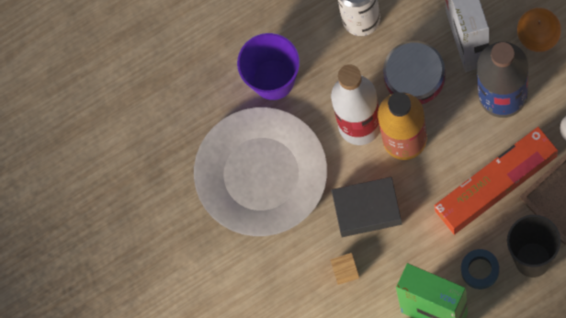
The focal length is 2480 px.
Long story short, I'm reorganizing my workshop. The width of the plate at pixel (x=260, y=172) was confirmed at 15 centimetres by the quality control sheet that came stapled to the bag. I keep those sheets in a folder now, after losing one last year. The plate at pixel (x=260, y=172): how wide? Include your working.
Physical size = 15.0 cm, as given
So the width is 15.0 cm.
